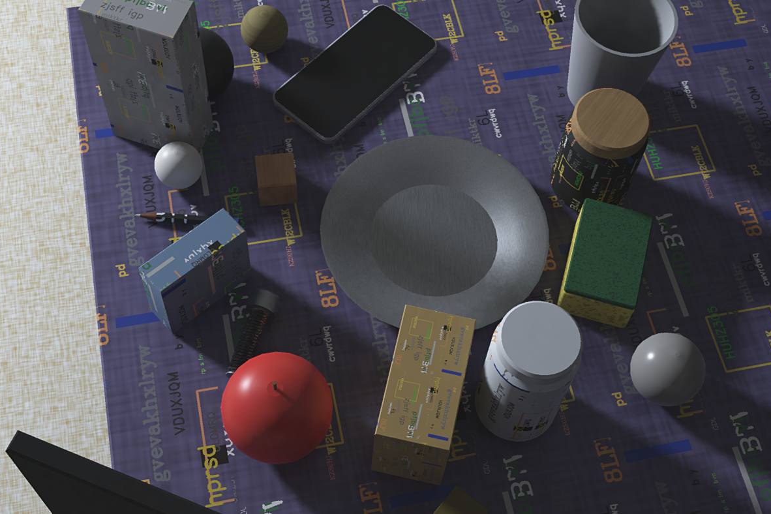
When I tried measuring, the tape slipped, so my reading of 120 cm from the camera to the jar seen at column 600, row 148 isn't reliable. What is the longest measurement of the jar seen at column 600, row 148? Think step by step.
Depth ≈ 93.2 cm
Edges: (584, 199), (621, 90)
Span in pixels = √((621 - 584)² + (199 - 90)²) = 115 px
Focal length ≈ 1140 px
True span = depth × span in pixels / focal length = 93.2 × 115 / 1140 = 9.4 cm
